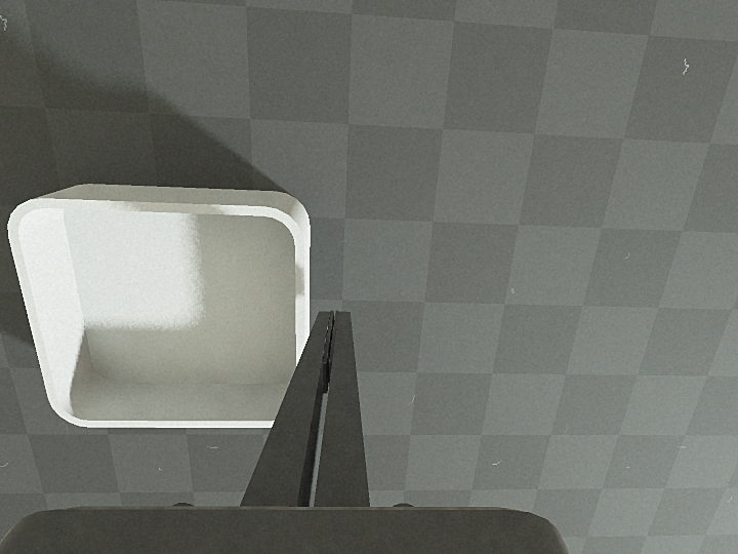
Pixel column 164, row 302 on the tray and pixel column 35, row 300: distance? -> 4.9 cm
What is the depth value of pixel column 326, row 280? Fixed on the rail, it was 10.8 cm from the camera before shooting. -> 10.8 cm
